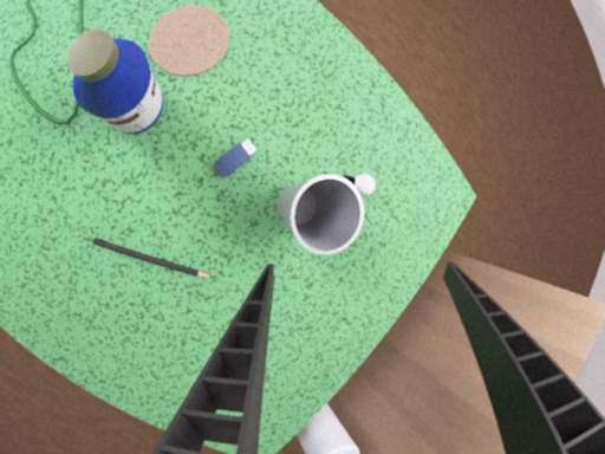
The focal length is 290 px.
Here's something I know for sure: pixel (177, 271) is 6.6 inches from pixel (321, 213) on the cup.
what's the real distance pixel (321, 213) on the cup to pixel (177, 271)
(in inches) 6.6 inches.
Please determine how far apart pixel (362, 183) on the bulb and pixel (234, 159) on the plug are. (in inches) 5.6 inches.
